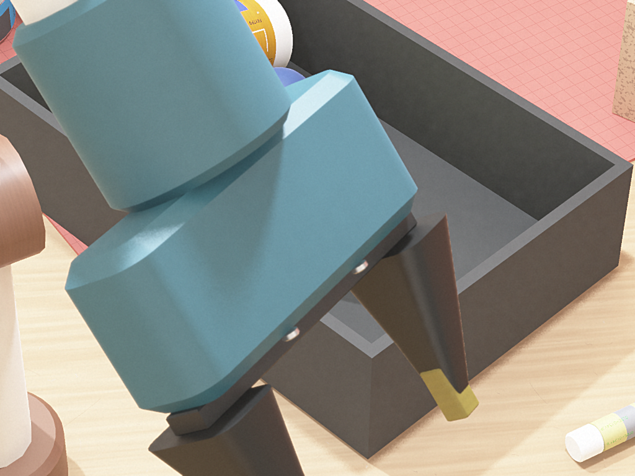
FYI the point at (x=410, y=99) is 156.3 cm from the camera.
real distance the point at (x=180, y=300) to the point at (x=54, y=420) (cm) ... 69
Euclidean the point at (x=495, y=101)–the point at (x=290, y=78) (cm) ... 14.5
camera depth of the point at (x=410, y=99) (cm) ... 156.3
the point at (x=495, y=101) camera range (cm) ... 149.1
